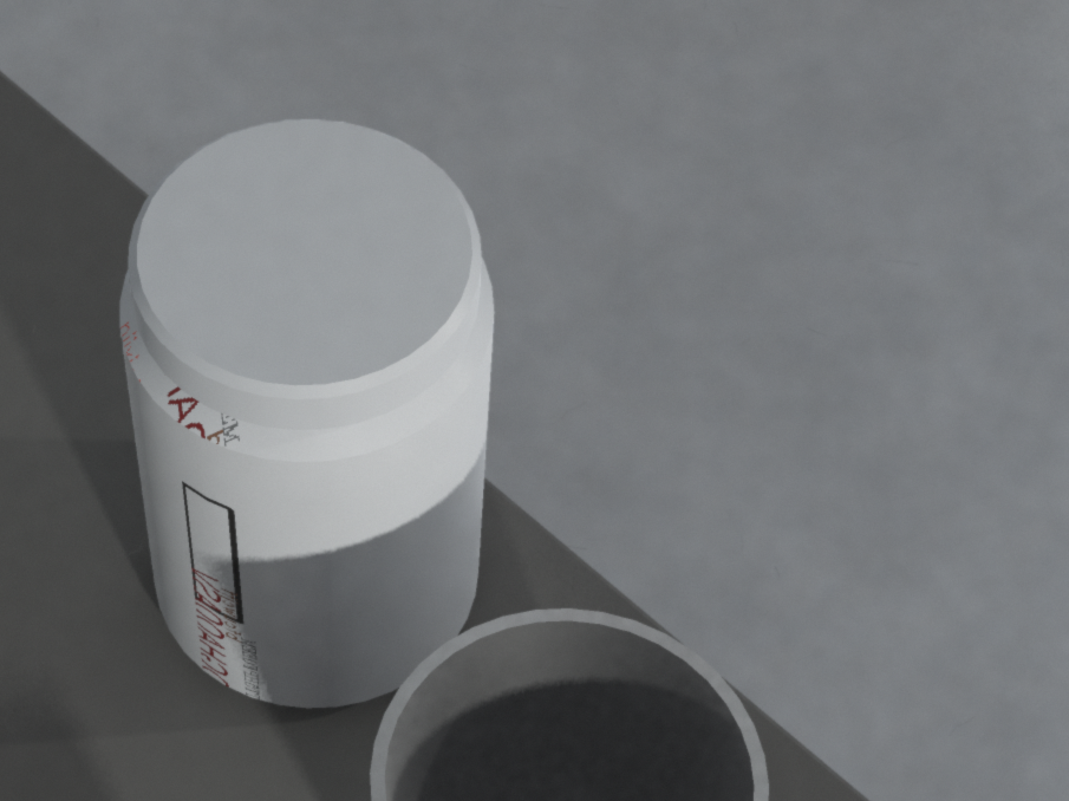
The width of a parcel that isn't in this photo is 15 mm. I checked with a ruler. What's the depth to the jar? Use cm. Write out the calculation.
True size: about 7.7 cm
Edge pixels: (132, 413), (487, 413)
Apparent size = 487 - 132 = 355 px
Focal length: about 2700 px
Depth = focal length * true size / apparent size = 2700 * 7.7 / 355 = 58.6 cm
